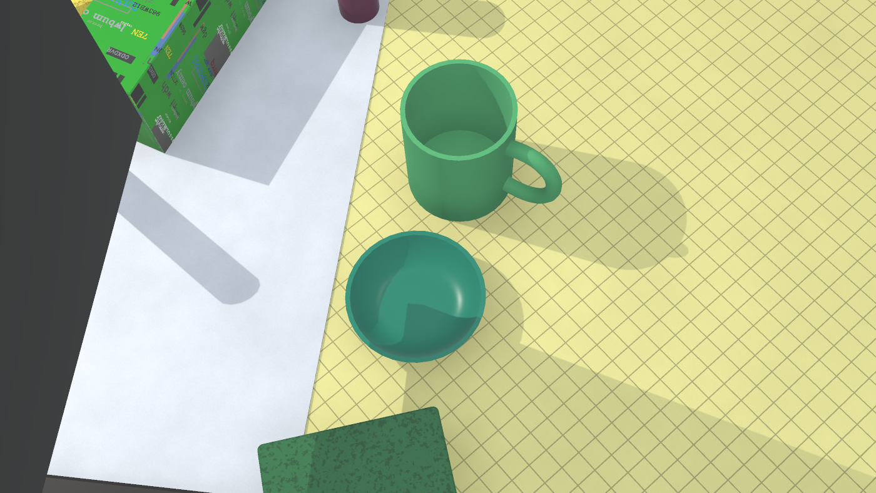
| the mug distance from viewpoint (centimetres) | 65.4 |
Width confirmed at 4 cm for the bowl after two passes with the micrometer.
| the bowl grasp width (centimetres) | 4 |
